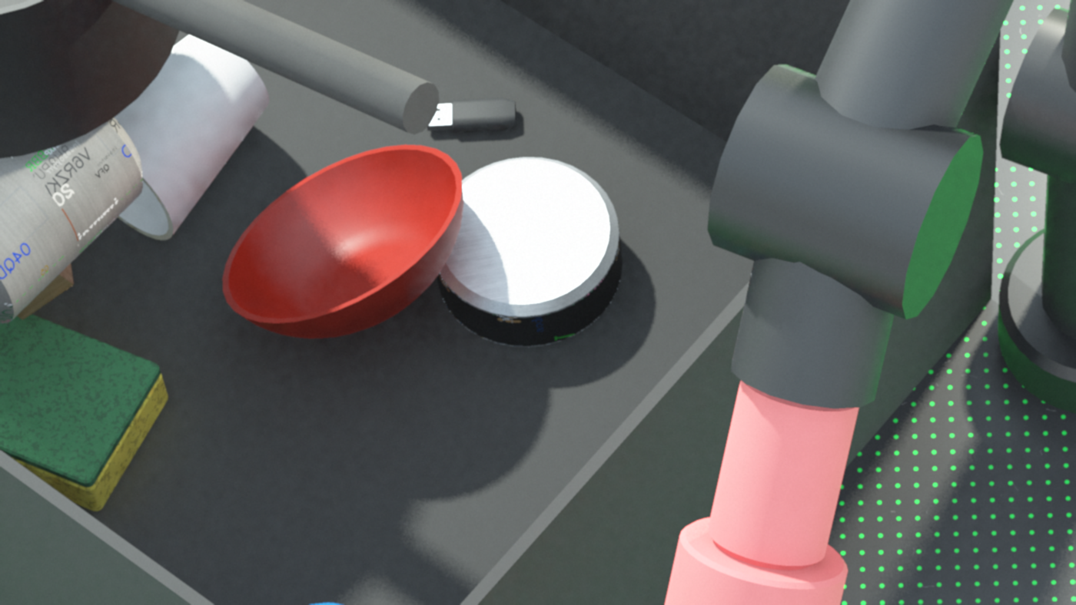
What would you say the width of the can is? 8 cm
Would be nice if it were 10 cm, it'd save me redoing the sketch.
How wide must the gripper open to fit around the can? 8 cm
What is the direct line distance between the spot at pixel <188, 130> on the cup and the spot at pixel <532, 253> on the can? 17 cm
